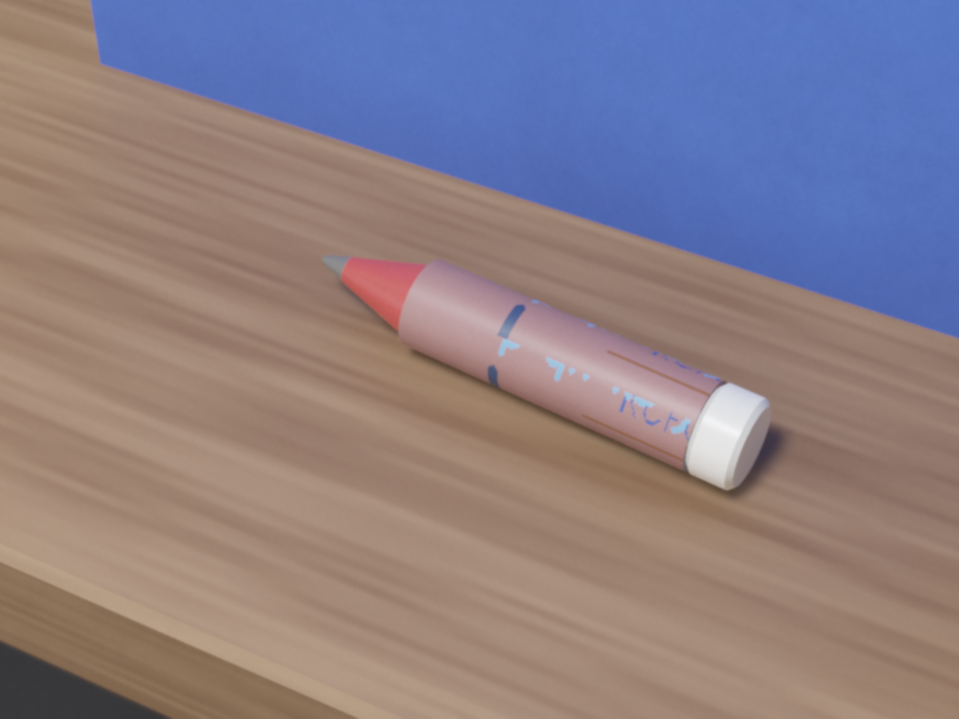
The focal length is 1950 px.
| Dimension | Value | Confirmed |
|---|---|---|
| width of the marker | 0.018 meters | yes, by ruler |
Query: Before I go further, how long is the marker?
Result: ~0.097 meters
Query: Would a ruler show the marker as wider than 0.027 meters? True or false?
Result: false
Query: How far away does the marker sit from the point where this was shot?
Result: ~0.371 meters
